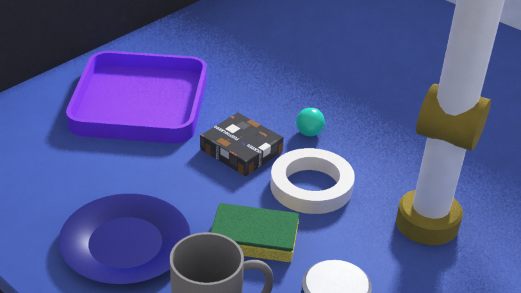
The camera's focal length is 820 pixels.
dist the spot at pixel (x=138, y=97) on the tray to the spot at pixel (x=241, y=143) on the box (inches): 8.9
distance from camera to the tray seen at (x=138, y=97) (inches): 51.8
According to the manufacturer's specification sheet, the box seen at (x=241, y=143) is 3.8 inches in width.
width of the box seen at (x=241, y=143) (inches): 3.8
